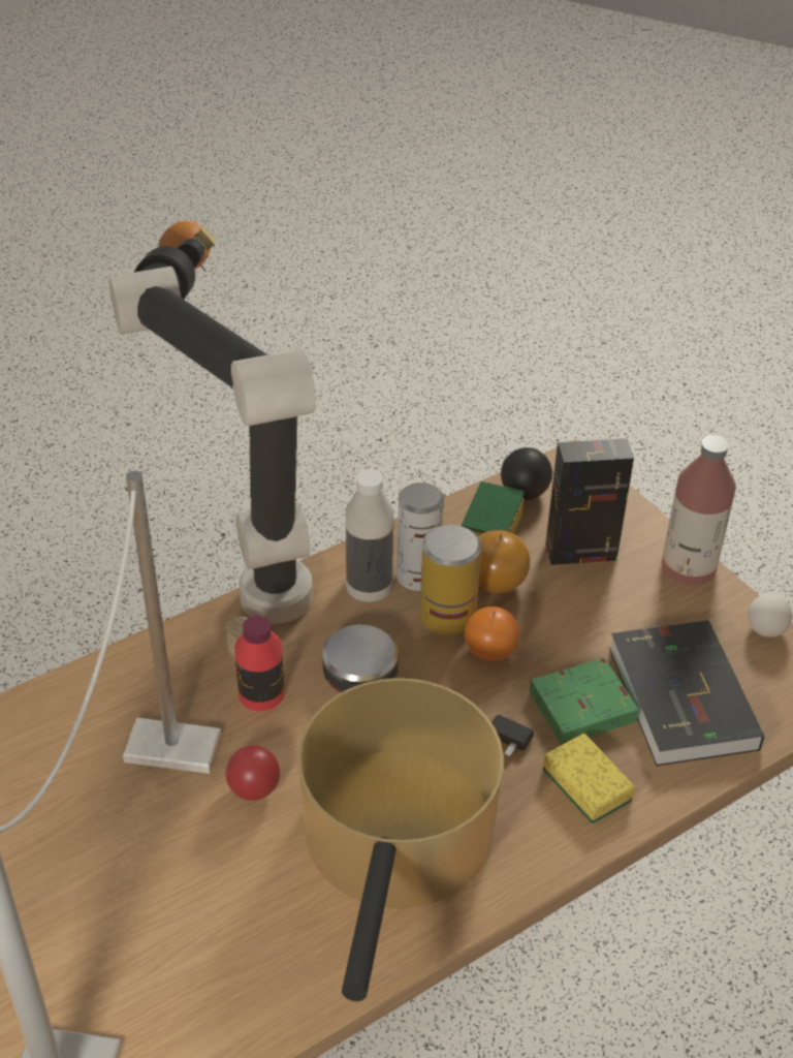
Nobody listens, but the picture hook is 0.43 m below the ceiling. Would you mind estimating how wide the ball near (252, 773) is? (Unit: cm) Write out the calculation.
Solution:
Depth ≈ 147.6 cm
Endpoints: (225, 772), (279, 772)
Apparent span = 279 - 225 = 54 px
Focal length ≈ 1440 px
Real span = depth * apparent span / focal length = 147.6 * 54 / 1440 = 5.5 cm
